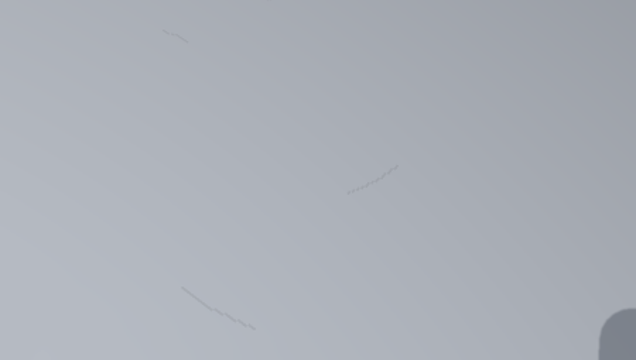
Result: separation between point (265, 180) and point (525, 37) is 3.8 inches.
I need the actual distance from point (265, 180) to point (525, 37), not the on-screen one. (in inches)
3.8 inches

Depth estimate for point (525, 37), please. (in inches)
9.2 inches

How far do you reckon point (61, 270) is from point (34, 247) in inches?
0.3 inches

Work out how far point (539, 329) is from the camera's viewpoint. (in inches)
7.2 inches

